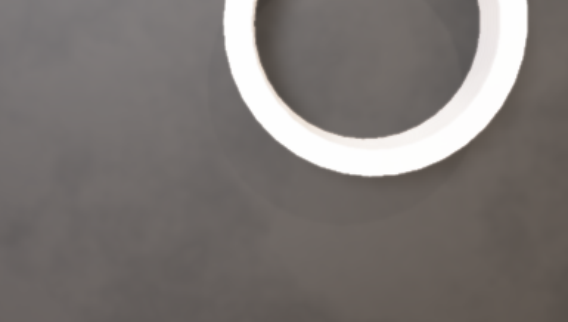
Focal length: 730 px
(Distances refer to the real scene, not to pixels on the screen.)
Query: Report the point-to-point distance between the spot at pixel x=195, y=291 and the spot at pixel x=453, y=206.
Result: Roughly 95 millimeters
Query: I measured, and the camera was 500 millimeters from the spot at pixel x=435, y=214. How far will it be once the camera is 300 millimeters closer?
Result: 200 millimeters
